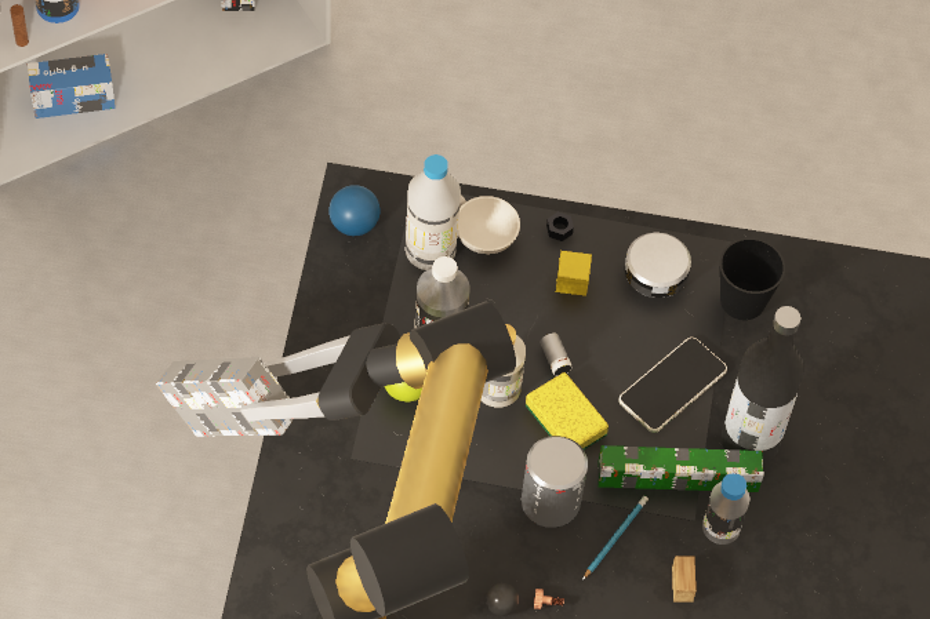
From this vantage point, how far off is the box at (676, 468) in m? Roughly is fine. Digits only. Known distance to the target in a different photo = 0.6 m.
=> 3
